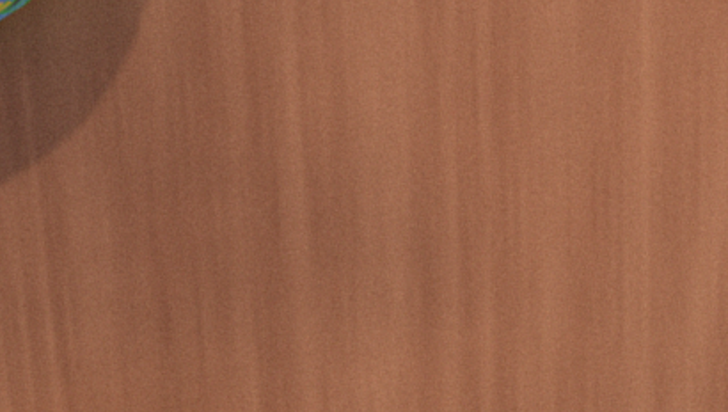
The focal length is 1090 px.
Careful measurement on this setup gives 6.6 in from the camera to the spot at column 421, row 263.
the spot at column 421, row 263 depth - 6.6 in.
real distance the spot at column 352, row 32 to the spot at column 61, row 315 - 2.4 in.
